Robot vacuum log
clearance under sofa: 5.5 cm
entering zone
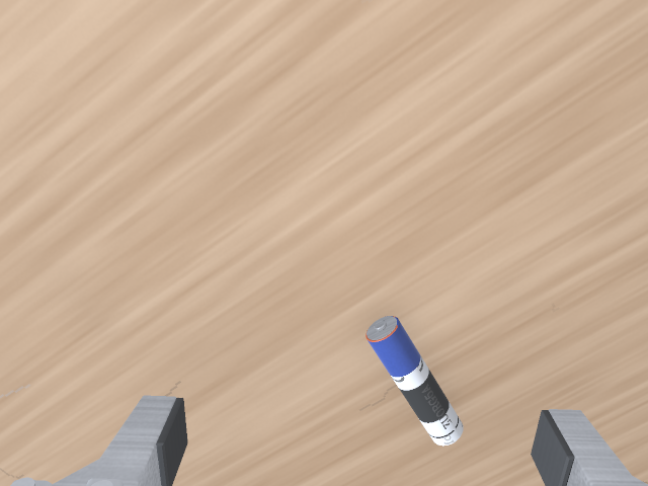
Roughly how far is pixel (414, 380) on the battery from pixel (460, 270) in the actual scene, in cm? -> about 3.3 cm
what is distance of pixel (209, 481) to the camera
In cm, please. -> about 16.8 cm
